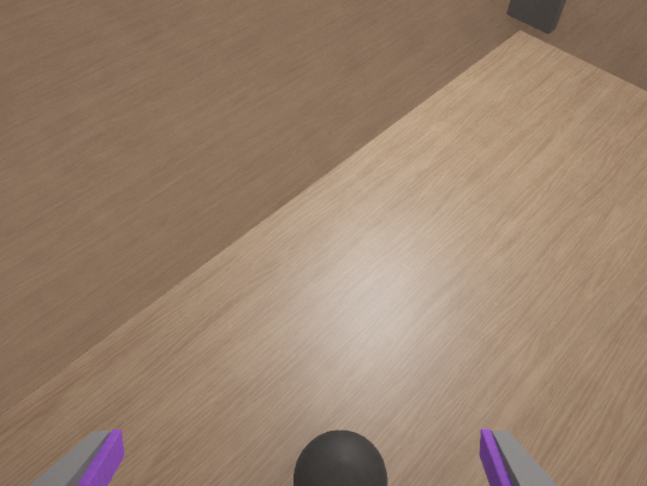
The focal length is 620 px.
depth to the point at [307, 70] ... 235 cm.
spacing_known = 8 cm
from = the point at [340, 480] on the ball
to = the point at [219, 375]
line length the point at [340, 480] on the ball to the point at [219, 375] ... 8 cm.
